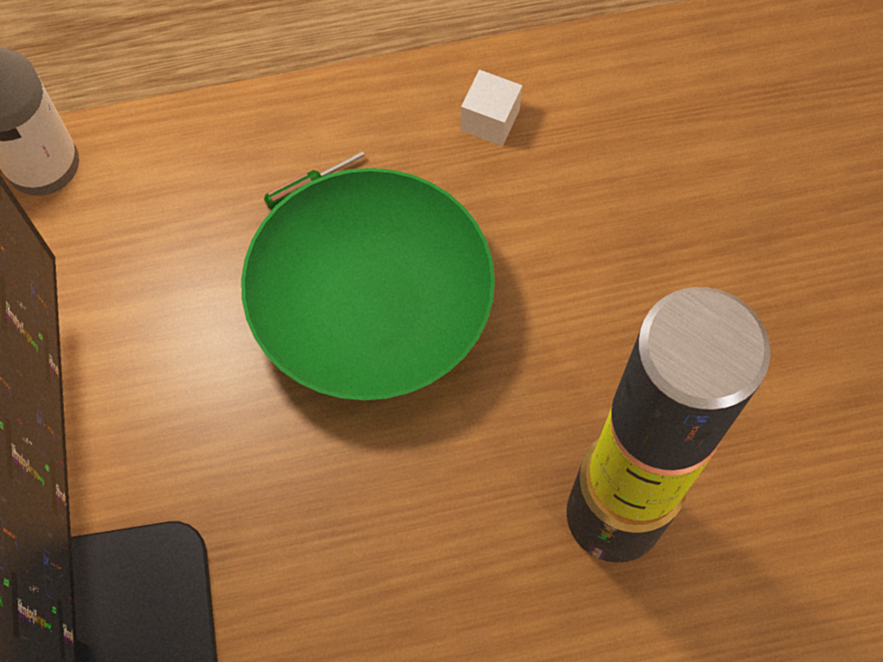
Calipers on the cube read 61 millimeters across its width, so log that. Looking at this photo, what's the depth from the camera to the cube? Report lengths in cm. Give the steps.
True size ≈ 6.1 cm (as stated)
Edges: (466, 98), (516, 117)
Size in the image = √((516 - 466)² + (117 - 98)²) = 53 px
Focal length ≈ 1270 px
Distance = focal length · true size / size in the image = 1270 · 6.1 / 53 = 146.2 cm
